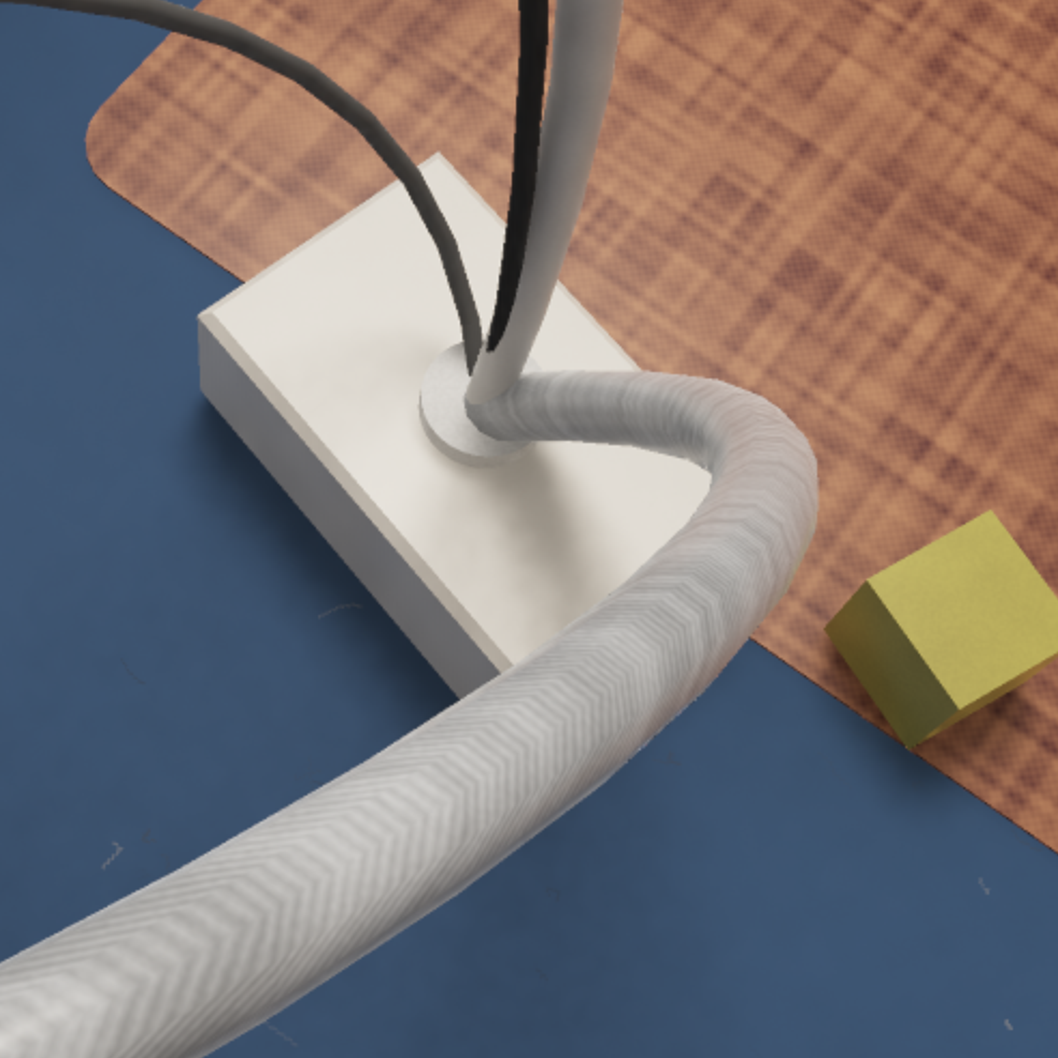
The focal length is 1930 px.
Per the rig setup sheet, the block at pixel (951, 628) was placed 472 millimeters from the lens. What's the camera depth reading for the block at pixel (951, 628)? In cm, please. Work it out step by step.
Distance ~ 47.2 cm, as given
Answer: 47.2 cm
